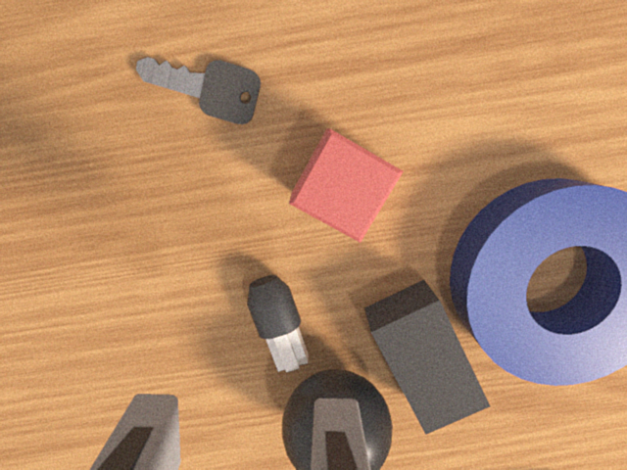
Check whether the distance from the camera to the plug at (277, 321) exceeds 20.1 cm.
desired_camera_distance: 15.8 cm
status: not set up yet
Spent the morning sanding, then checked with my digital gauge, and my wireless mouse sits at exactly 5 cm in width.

No.

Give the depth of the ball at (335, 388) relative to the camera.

14.7 cm.

